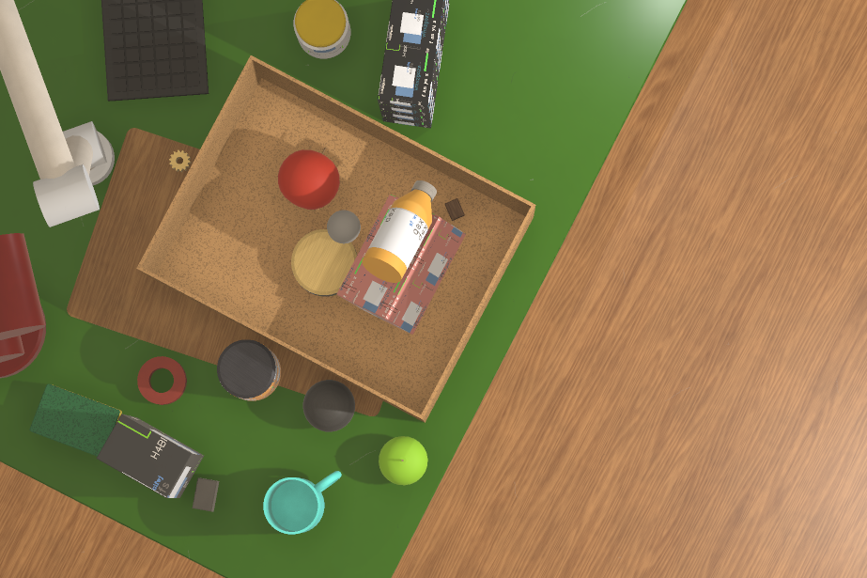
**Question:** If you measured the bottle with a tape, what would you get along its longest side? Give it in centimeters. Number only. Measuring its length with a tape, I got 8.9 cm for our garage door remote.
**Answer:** 14

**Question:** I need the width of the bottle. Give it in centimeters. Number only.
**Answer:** 5

